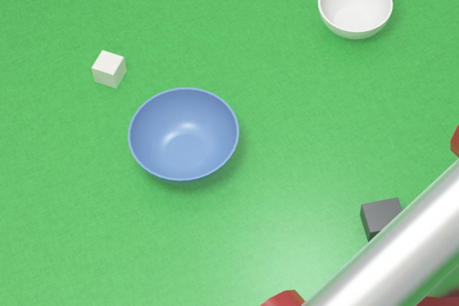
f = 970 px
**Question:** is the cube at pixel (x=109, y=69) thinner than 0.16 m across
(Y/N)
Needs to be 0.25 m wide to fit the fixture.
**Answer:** Y

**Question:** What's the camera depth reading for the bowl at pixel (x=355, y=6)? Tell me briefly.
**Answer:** About 1.5 m.

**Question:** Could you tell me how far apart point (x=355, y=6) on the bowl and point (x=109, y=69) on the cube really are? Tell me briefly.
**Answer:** Straight line: 0.39 m.

